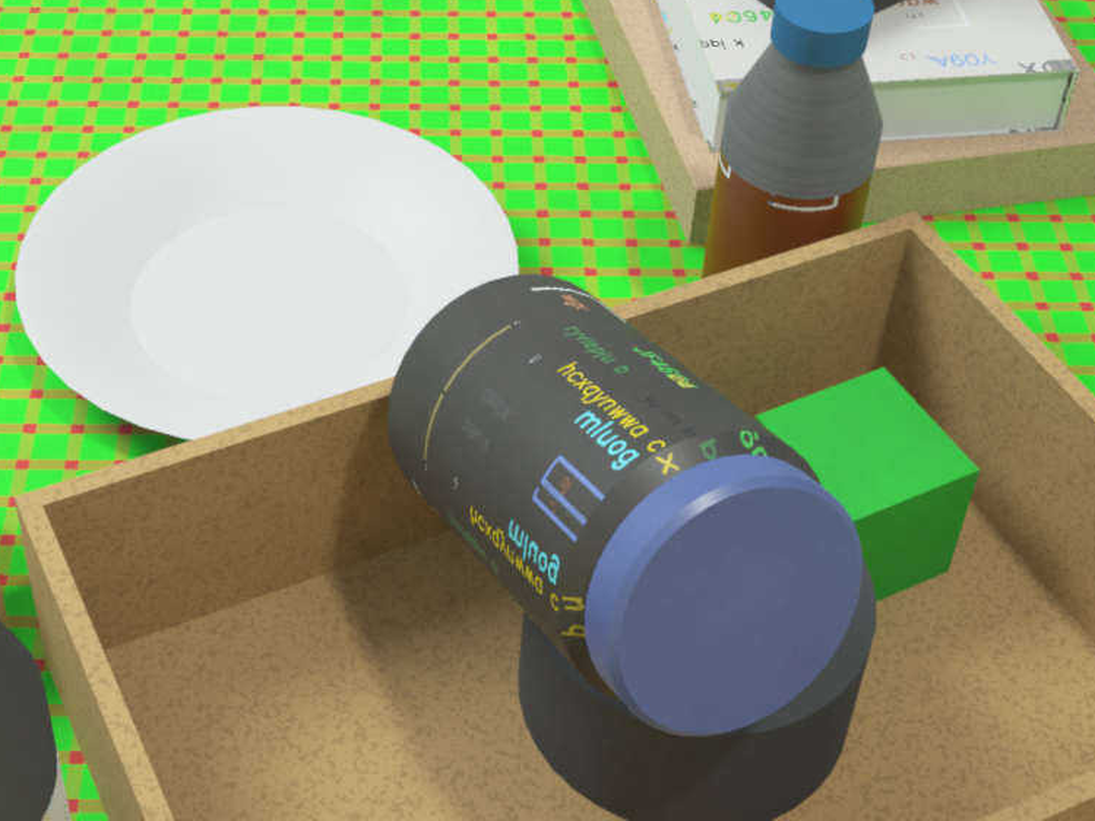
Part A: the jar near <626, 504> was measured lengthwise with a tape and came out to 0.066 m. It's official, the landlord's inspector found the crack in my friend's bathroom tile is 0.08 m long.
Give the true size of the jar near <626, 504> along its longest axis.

0.066 m.

